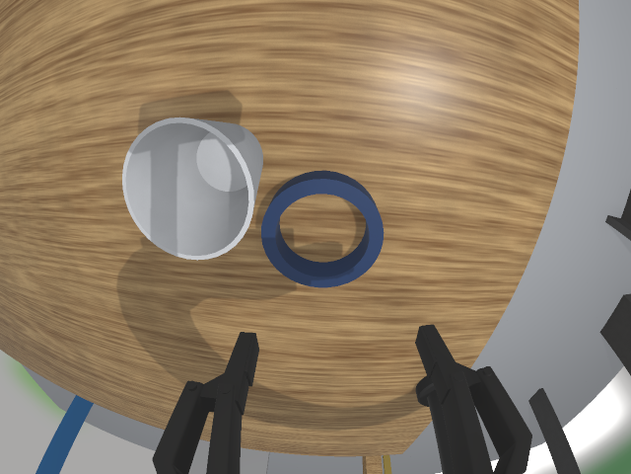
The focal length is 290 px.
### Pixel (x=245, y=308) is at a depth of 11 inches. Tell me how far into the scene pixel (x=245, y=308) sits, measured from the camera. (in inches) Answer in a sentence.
I'll go with the given 11 inches.

